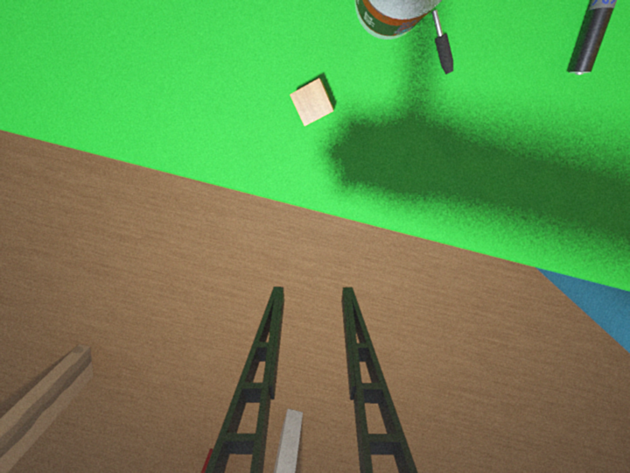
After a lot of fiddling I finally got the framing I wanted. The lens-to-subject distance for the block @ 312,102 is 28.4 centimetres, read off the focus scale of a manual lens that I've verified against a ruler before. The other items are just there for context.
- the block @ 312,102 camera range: 28.4 centimetres
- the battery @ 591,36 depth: 25.8 centimetres
